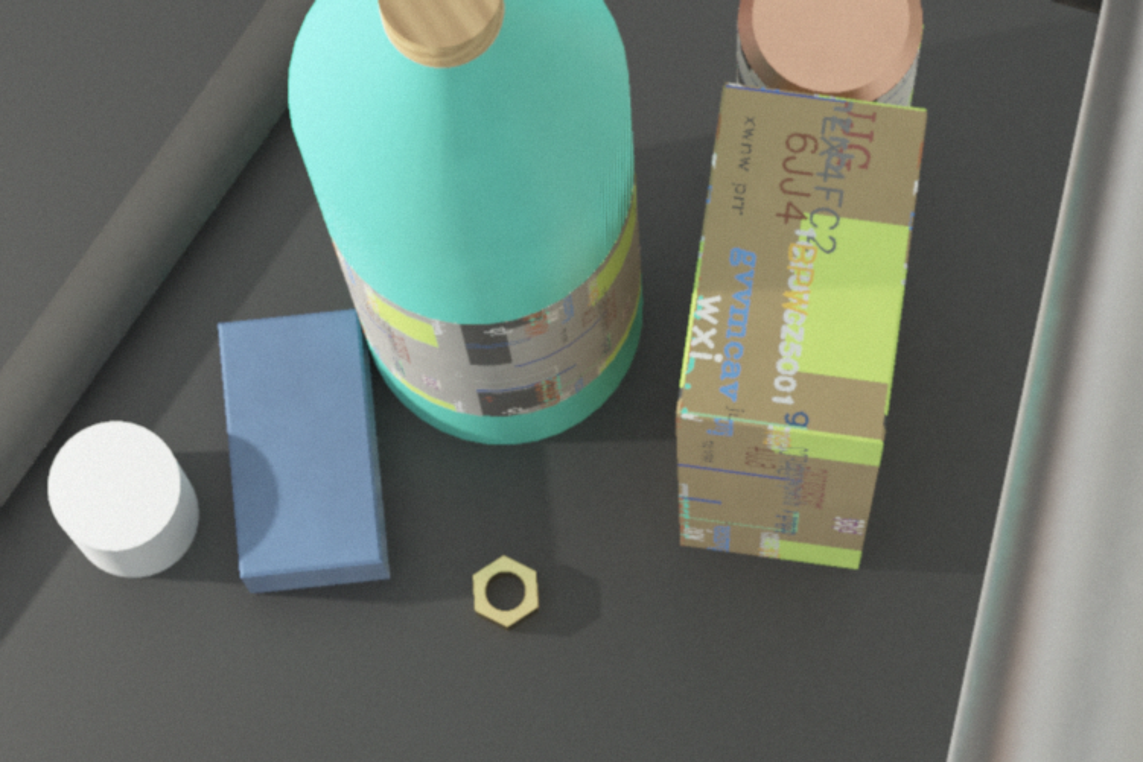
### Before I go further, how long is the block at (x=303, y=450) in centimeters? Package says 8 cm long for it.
8 cm

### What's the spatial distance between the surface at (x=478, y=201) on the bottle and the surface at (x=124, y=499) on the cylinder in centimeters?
Around 23 cm

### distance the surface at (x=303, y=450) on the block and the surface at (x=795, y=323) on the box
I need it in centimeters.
Around 20 cm

